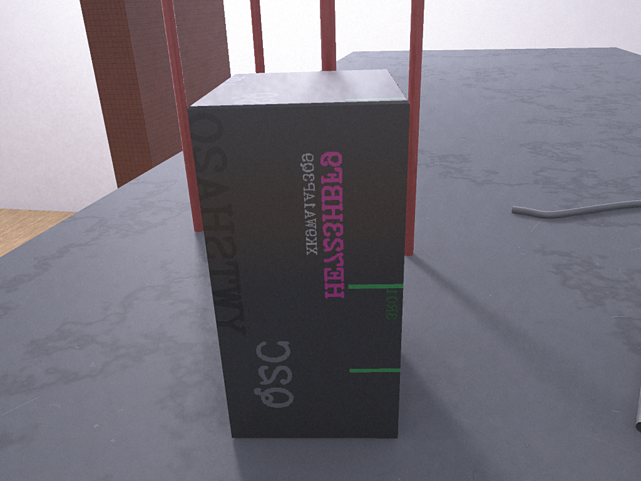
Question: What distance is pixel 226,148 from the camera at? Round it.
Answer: ~16 centimeters.

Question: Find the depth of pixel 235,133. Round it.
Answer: ~15 centimeters.

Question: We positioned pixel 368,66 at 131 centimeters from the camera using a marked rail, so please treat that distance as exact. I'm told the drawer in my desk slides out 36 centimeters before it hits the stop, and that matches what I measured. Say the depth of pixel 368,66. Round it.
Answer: 131 centimeters.

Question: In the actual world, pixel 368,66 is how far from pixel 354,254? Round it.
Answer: ~123 centimeters.

